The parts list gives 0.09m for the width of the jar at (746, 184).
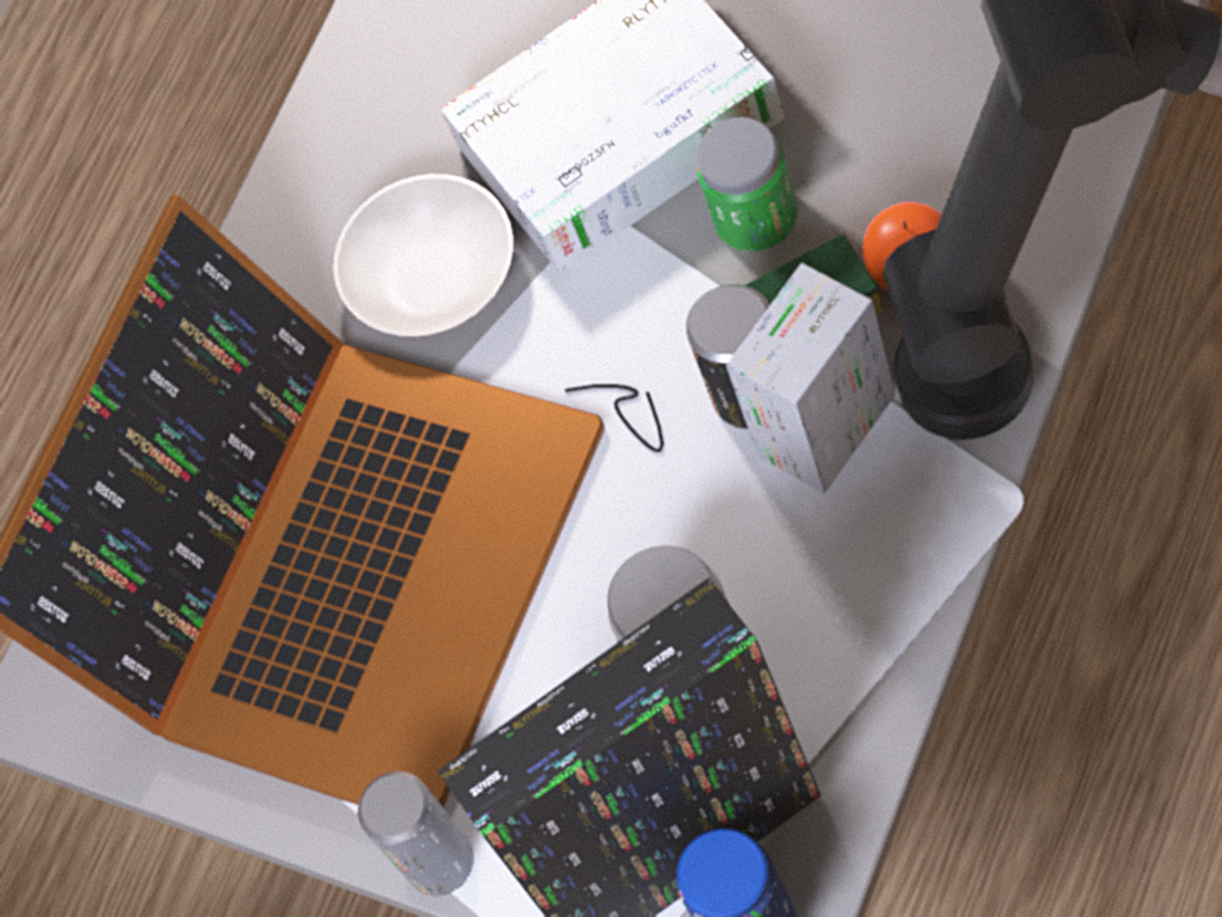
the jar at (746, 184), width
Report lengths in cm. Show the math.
Actual span = 9.0 cm (given)
Answer: 9.0 cm
